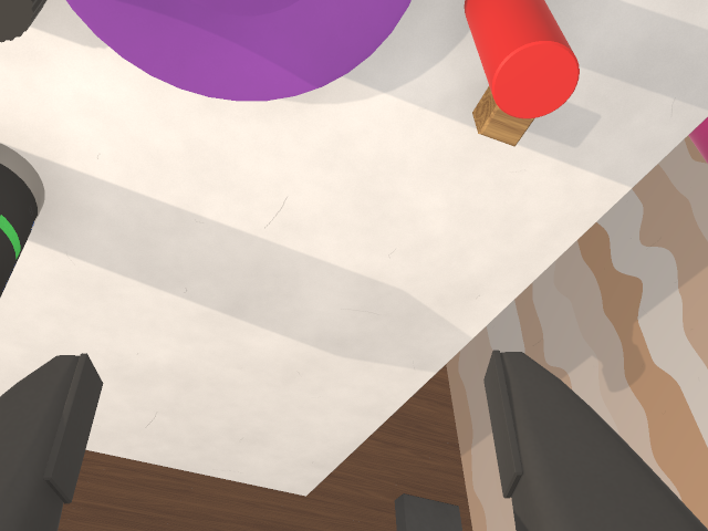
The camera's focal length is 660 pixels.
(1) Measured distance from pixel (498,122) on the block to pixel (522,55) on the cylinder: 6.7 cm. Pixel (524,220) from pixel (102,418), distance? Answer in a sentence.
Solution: Measured point to point, pixel (524,220) and pixel (102,418) are 31.1 cm apart.
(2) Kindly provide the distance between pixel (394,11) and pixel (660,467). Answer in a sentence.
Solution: A straight line from pixel (394,11) to pixel (660,467) would be 38 cm long.
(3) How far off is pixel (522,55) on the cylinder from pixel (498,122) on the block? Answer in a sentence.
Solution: Measured in 3D, the distance from pixel (498,122) on the block to pixel (522,55) on the cylinder is 6.7 cm.
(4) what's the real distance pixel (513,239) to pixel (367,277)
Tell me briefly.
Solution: From pixel (513,239) to pixel (367,277) it is 8 cm.
